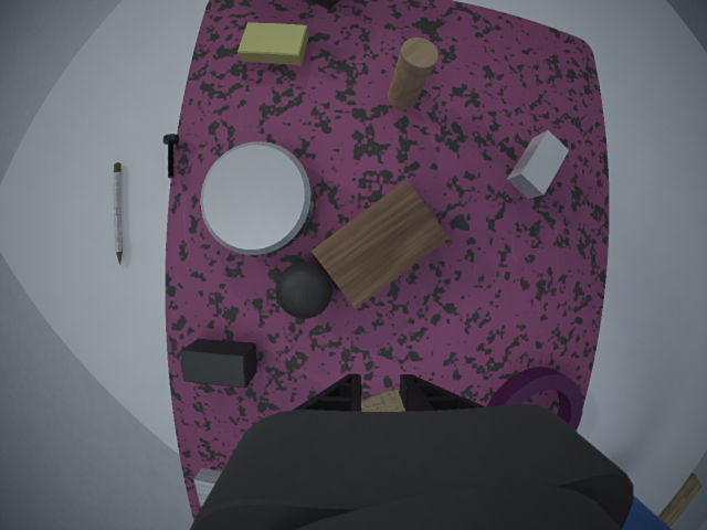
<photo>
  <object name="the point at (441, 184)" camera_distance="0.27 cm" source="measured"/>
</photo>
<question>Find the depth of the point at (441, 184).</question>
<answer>Roughly 0.27 m. The 0.27 cm figure must have the wrong number or unit.</answer>
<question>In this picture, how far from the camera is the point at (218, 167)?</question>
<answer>0.23 m.</answer>
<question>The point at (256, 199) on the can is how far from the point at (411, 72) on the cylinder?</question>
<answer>0.14 m.</answer>
